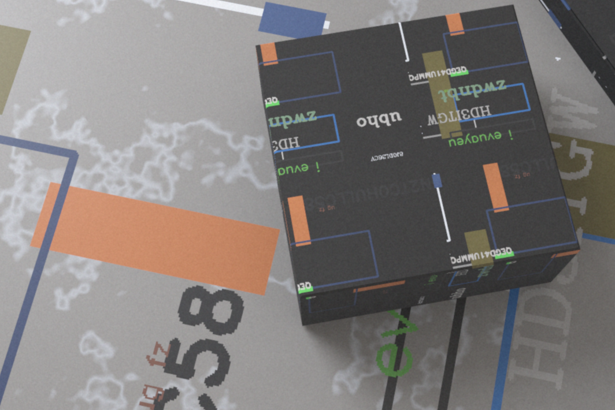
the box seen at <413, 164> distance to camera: 0.35 m
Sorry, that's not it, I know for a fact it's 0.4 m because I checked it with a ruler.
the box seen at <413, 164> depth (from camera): 0.4 m
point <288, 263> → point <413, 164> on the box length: 0.08 m
